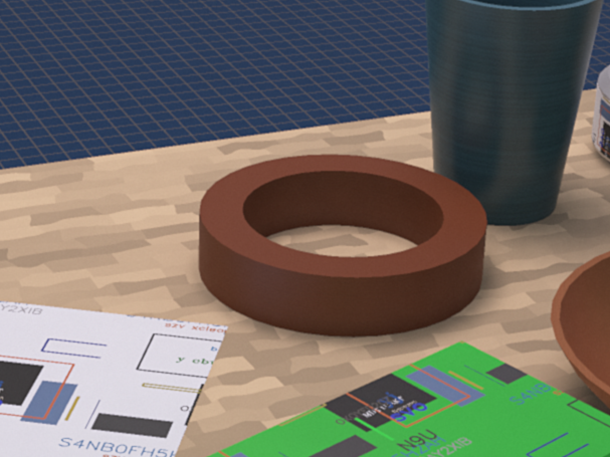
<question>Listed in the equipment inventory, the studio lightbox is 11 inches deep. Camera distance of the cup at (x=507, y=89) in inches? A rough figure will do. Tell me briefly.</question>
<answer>The cup at (x=507, y=89) is at a depth of 30 inches.</answer>
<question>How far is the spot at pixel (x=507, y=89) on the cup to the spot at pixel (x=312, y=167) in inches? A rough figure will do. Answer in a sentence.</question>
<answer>The straight-line distance between the spot at pixel (x=507, y=89) on the cup and the spot at pixel (x=312, y=167) is 3 inches.</answer>
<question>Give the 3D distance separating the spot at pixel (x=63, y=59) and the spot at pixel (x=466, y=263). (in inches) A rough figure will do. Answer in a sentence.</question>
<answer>Going straight from the spot at pixel (x=63, y=59) to the spot at pixel (x=466, y=263) covers 88 inches.</answer>
